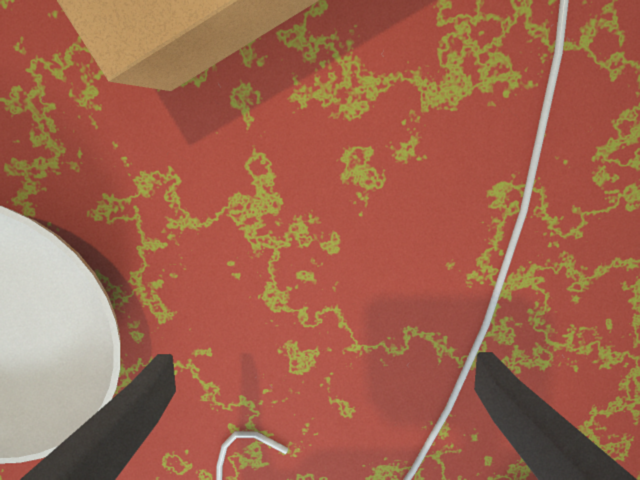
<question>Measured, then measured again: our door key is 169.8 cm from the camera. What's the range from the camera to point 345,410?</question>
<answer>24.9 cm</answer>
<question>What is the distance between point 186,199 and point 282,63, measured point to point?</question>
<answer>7.7 cm</answer>
